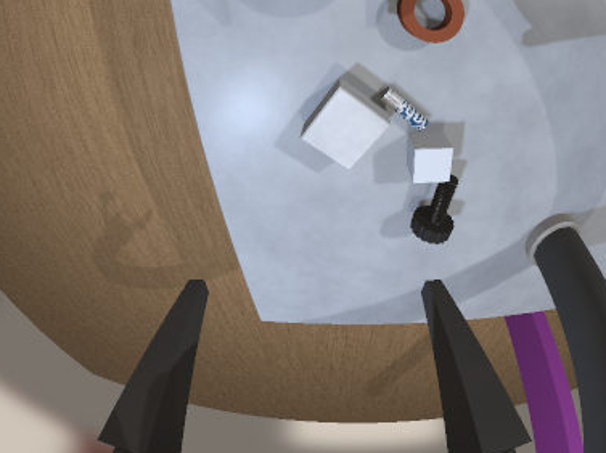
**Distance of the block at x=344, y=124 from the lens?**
around 243 mm

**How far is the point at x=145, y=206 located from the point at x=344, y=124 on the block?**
around 1271 mm

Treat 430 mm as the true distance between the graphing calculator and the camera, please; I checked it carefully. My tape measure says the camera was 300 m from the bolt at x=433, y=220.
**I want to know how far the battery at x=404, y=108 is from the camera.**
around 246 mm

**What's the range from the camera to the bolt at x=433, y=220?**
300 m can't be right. It looks like about 305 mm.

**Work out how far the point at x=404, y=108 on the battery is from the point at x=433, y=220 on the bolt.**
around 125 mm

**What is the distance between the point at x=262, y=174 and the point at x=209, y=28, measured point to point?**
around 163 mm

